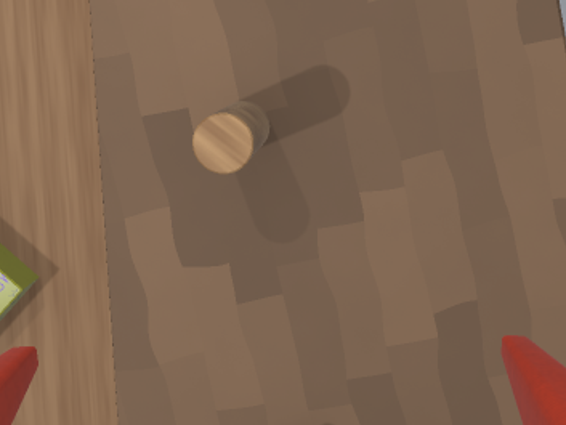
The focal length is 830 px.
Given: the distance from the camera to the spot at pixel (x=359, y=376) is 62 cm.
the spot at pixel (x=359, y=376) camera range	62 cm
